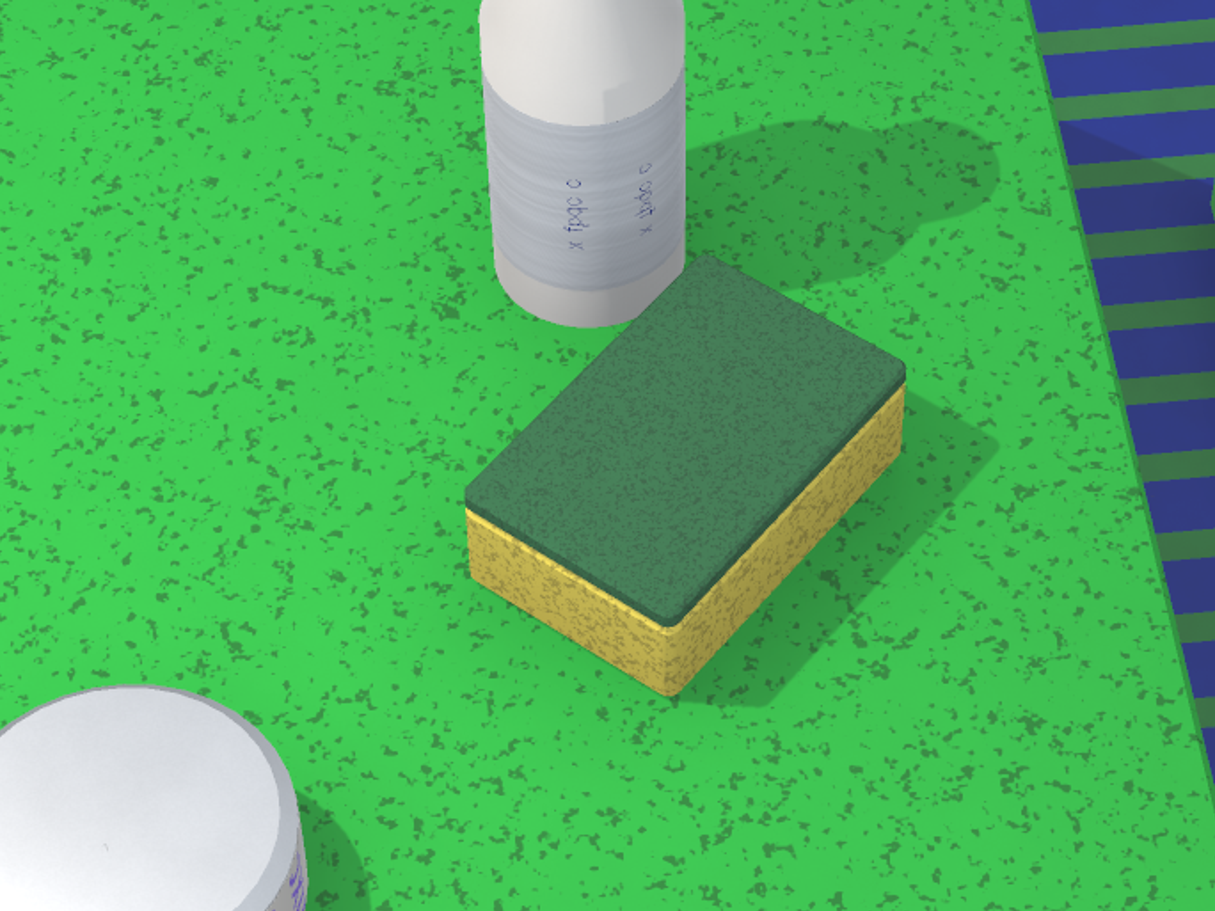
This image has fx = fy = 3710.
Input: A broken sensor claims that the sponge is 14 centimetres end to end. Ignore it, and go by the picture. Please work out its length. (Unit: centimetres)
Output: 10.8
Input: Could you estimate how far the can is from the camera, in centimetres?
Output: 86.4
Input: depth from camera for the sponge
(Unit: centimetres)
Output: 92.9
